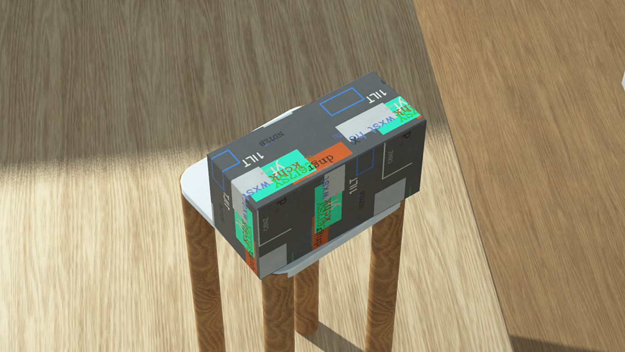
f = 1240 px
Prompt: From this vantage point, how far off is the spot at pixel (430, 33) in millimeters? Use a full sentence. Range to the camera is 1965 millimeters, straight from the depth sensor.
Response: The spot at pixel (430, 33) is at a depth of 1965 mm.

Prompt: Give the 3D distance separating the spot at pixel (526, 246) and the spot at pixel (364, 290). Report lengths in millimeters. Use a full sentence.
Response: The 3D distance between the spot at pixel (526, 246) and the spot at pixel (364, 290) comes to 903 mm.

